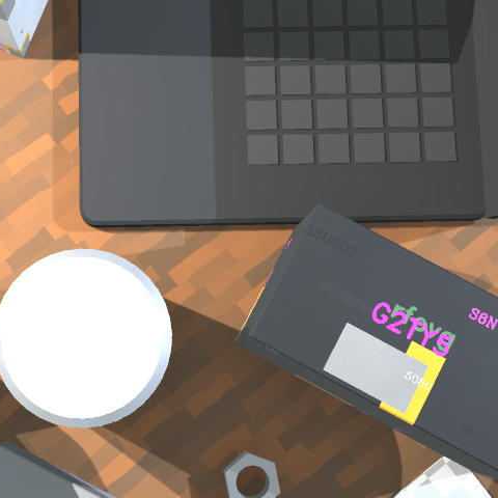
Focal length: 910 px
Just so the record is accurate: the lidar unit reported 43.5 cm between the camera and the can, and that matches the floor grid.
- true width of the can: 8.6 cm
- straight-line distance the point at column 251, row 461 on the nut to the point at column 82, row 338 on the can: 16.1 cm
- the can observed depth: 43.5 cm
